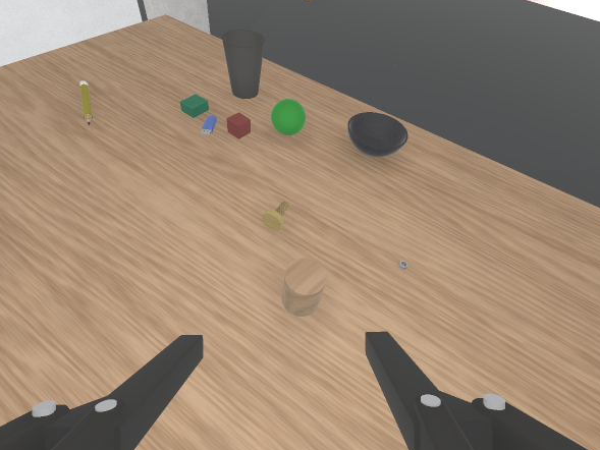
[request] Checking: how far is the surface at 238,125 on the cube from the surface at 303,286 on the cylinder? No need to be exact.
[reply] About 30 cm.
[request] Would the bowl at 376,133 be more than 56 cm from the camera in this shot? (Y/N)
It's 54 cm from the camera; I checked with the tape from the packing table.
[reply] N.
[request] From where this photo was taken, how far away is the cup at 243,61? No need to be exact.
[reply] About 52 cm.
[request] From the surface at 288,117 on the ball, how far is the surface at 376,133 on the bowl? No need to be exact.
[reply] About 15 cm.
